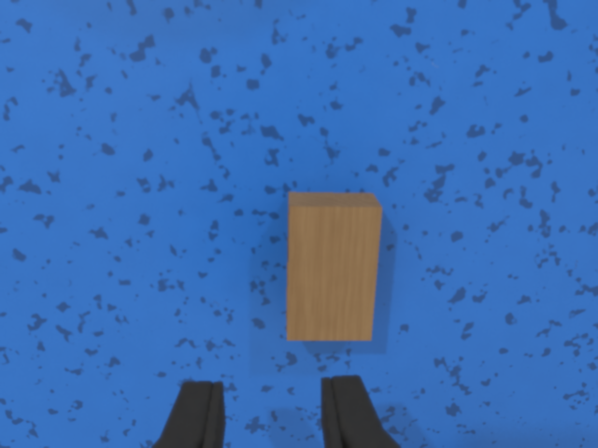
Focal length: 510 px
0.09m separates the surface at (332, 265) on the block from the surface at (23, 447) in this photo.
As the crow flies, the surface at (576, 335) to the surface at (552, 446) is 0.03m.
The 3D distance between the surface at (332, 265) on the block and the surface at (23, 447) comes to 0.09m.
